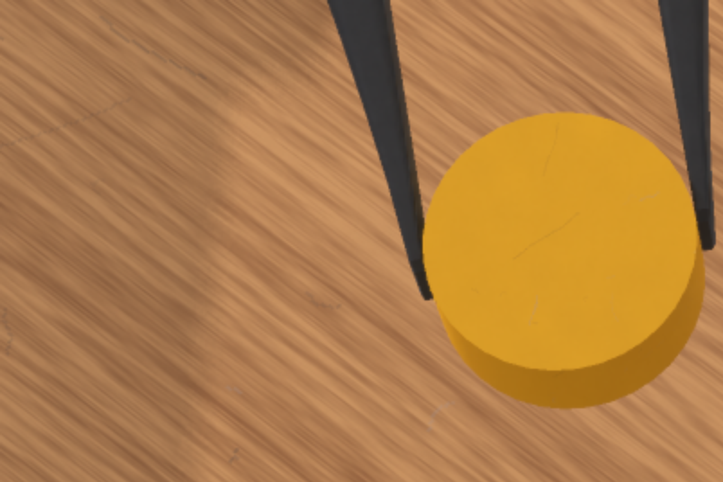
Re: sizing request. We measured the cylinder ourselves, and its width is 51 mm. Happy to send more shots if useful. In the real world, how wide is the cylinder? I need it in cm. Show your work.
True size = 5.1 cm (as stated)
Answer: 5.1 cm
